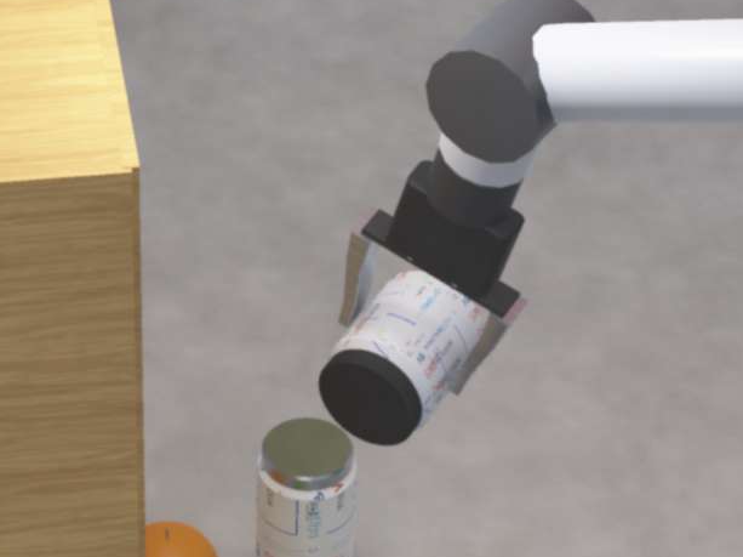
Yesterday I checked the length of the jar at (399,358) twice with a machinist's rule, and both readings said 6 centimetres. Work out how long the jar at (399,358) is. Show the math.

Physical size ≈ 6.0 cm (your figure)
There's nothing to calculate: the length is 6.0 cm.
